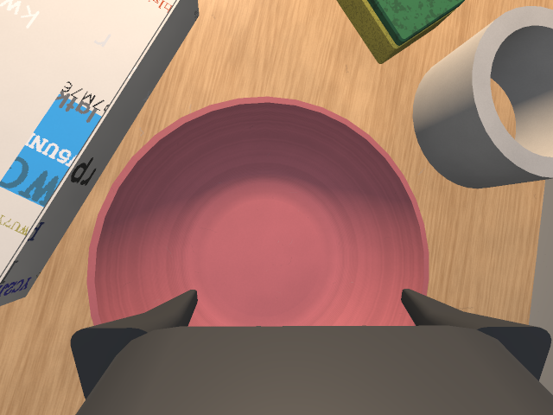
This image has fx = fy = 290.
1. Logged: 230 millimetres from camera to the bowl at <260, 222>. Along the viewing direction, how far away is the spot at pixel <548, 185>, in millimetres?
1842 millimeters
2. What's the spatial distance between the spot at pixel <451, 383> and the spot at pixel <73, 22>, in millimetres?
267 millimeters
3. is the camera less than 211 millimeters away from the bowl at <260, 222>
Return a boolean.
false
